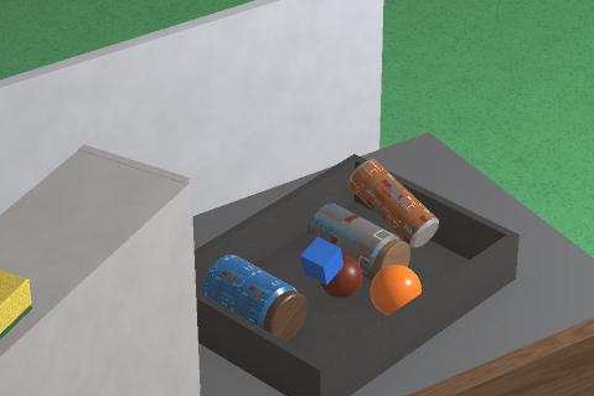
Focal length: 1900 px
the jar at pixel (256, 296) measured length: 0.14 metres
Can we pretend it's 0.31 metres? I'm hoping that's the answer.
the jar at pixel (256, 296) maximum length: 0.14 metres
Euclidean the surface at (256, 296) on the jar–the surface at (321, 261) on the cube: 0.1 metres
